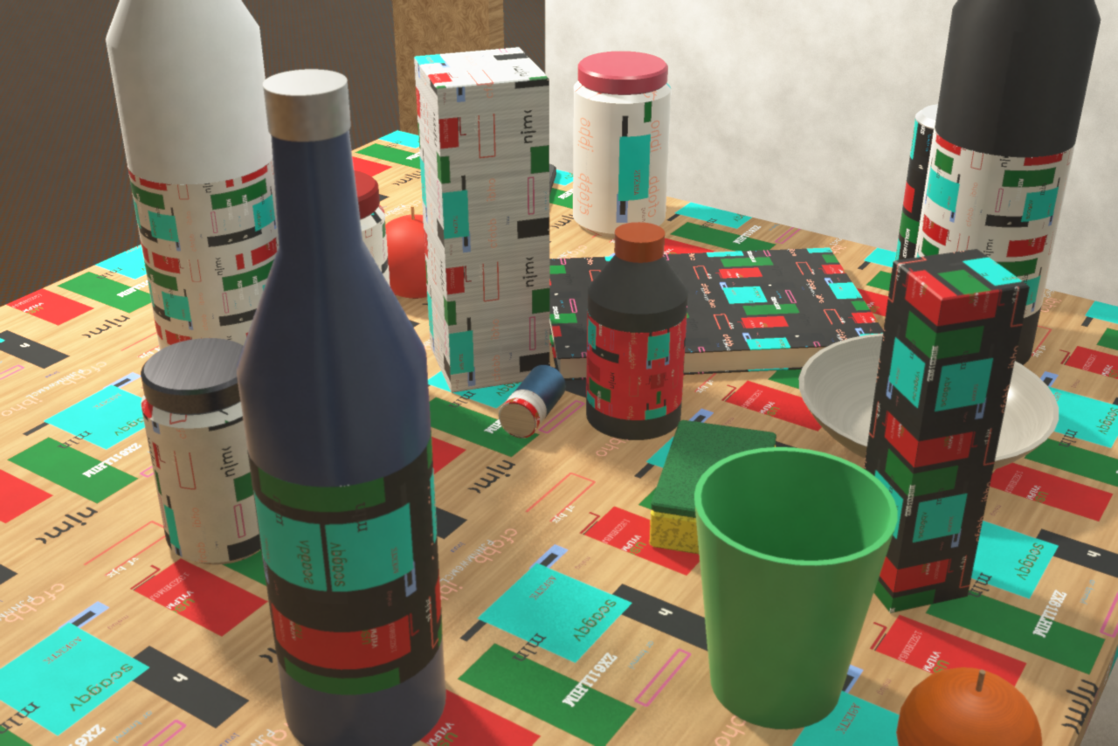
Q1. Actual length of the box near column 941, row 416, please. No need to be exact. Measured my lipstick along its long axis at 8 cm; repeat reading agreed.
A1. 19 cm

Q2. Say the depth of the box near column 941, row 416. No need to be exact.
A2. 62 cm

